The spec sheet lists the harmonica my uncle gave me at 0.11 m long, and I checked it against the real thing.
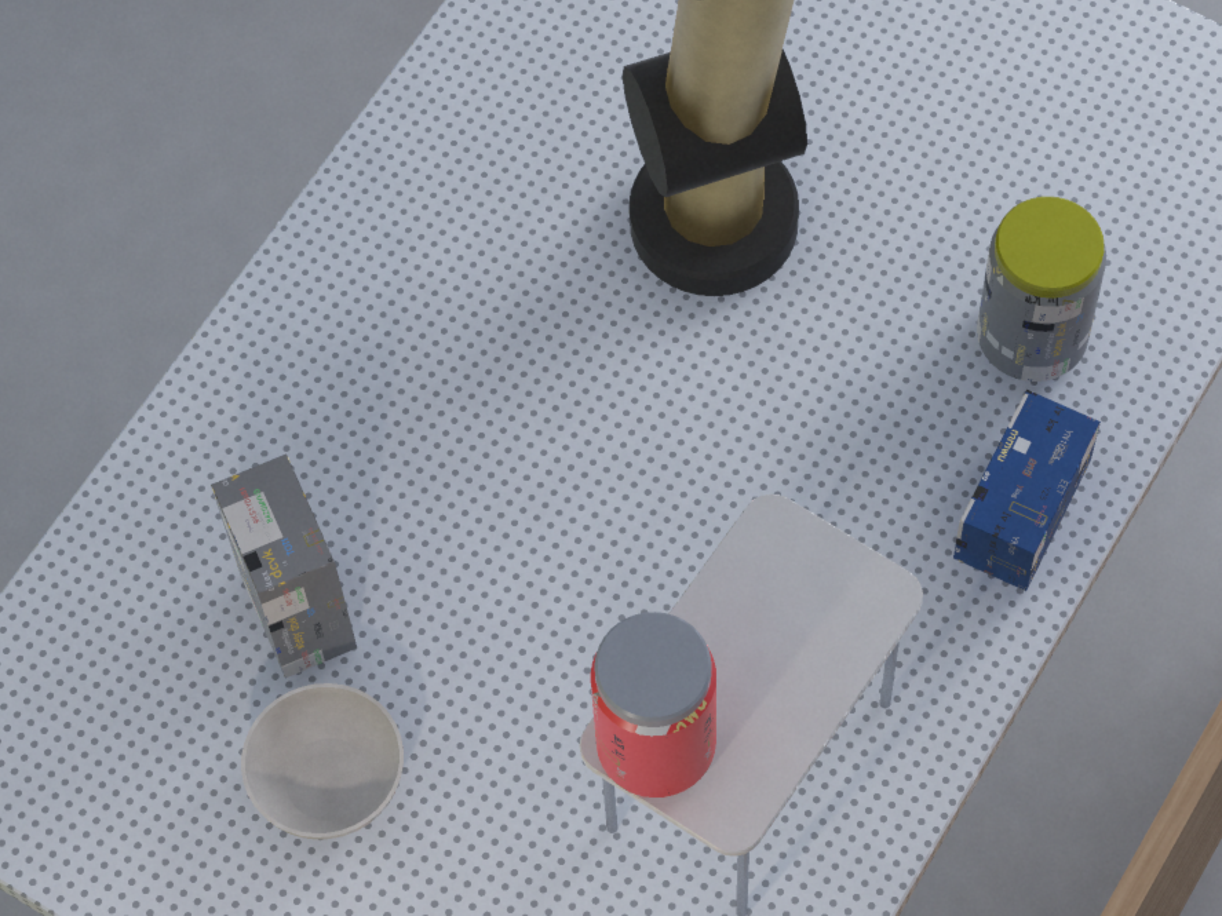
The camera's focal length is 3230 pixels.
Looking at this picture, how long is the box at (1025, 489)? 0.14 m
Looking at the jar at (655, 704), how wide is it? 0.08 m
